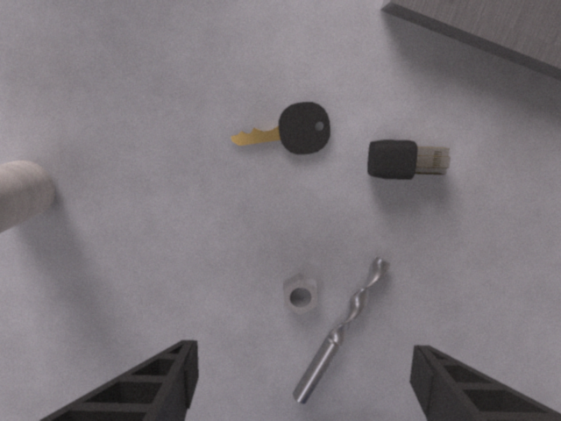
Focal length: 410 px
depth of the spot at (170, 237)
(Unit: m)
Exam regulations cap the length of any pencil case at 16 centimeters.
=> 0.196 m
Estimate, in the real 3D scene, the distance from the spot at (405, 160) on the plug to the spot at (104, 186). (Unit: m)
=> 0.136 m
